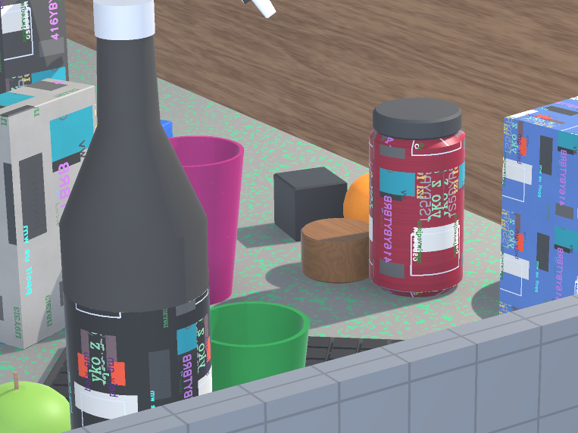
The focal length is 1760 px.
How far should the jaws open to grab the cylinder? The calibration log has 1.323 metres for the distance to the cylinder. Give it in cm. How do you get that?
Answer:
Distance ≈ 132.3 cm (your figure)
Endpoints: (301, 250), (368, 250)
Size in pixels = 368 − 301 = 67 px
Physical size = distance × size in pixels / focal length = 132.3 × 67 / 1760 = 5.0 cm
